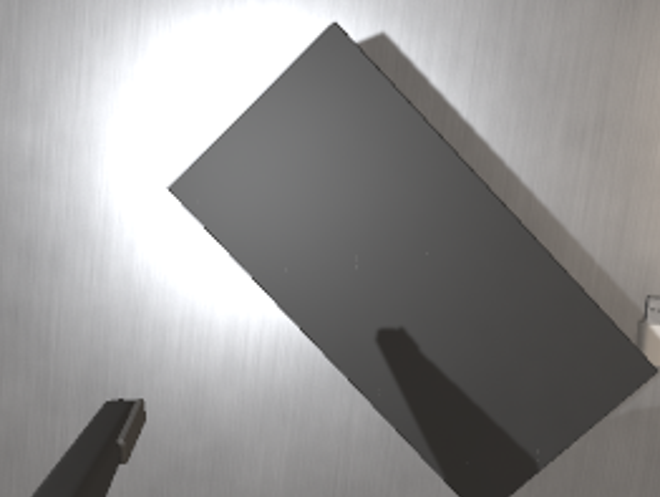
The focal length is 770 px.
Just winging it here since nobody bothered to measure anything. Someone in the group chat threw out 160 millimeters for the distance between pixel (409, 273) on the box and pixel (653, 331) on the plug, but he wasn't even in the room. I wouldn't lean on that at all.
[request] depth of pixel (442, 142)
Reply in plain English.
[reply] Approximately 303 millimeters.
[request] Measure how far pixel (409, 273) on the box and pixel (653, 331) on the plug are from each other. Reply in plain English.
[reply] ~133 millimeters
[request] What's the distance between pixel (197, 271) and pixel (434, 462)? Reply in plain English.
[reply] It's about 152 millimeters.
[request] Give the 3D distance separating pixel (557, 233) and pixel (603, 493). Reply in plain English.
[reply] Roughly 133 millimeters in a straight line.
